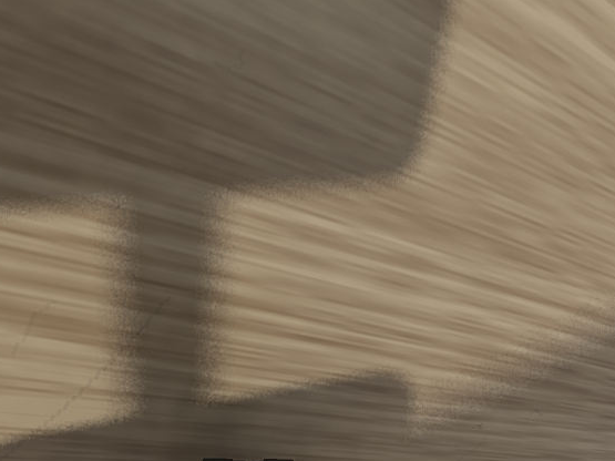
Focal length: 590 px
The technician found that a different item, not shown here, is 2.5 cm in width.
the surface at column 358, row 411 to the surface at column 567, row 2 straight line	8.2 cm.
